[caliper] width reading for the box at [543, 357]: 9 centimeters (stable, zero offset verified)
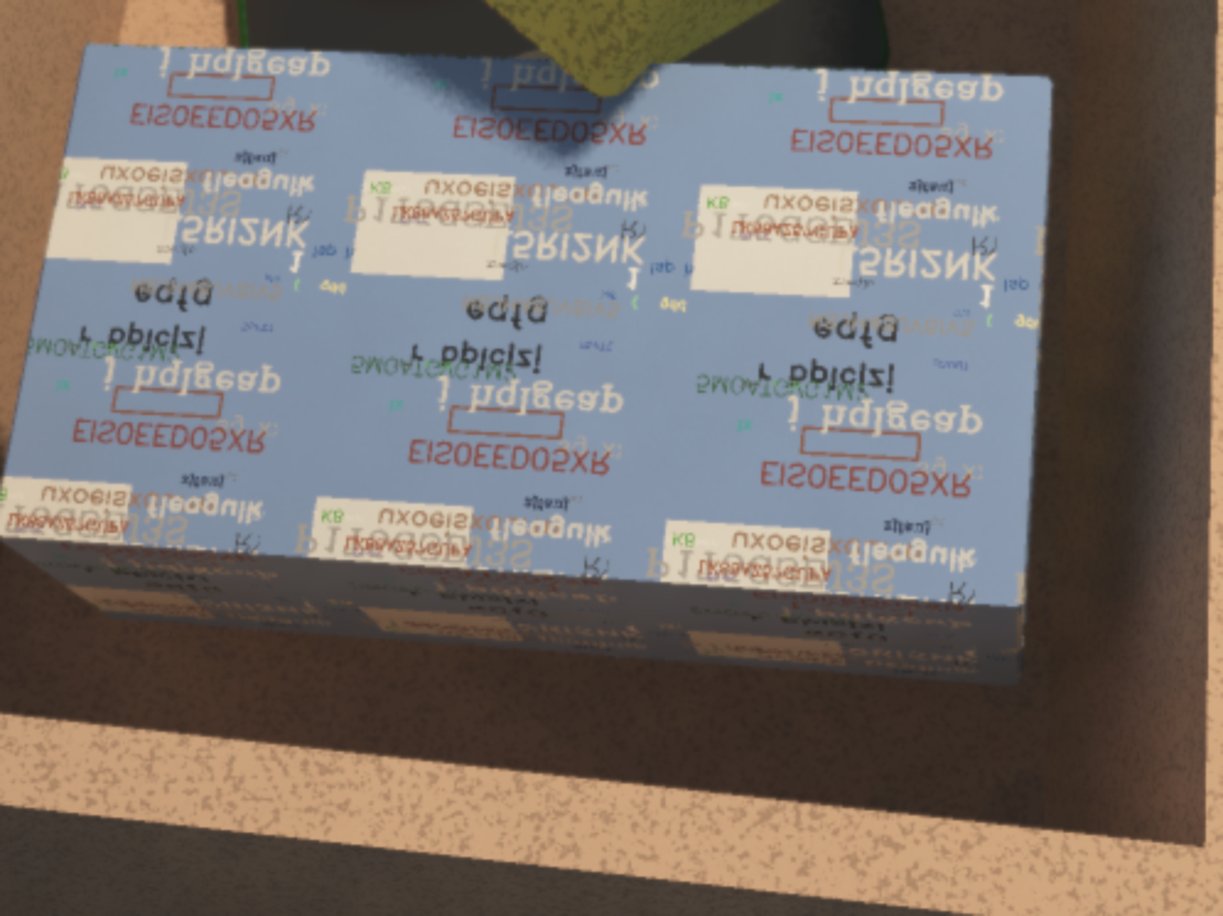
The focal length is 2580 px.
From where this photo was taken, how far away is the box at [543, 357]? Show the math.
True size = 9.0 cm (as stated)
Opposite edges: (505, 646), (538, 60)
Size in the image = √((538 − 505)² + (646 − 60)²) = 587 px
Distance = focal length × true size / size in the image = 2580 × 9.0 / 587 = 39.6 cm
